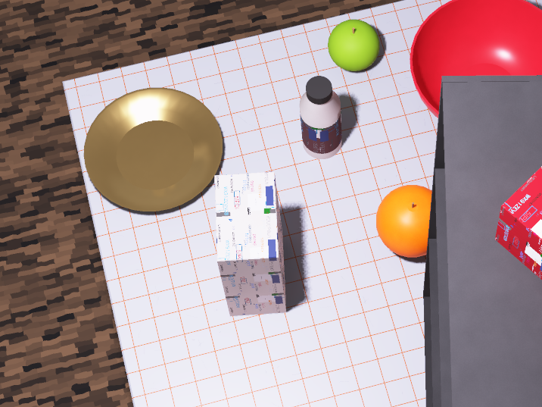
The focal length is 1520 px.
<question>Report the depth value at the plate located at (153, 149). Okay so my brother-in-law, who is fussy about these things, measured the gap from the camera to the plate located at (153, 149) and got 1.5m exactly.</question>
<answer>1.5m</answer>
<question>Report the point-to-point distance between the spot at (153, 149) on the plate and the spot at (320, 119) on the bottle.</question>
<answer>0.2m</answer>
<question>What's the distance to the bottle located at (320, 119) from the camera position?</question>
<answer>1.4m</answer>
